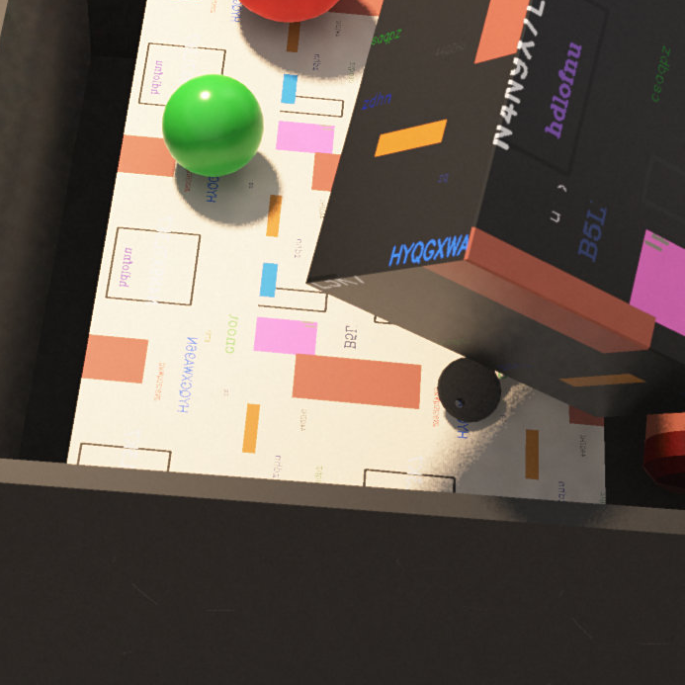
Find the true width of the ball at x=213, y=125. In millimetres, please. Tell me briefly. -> Roughly 42 millimetres.
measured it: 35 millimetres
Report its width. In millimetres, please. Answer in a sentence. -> I'll go with the given 35 millimetres.
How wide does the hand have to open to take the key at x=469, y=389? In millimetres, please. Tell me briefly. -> 22 millimetres wide.
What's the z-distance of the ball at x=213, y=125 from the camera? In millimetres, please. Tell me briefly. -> 763 millimetres from the camera.
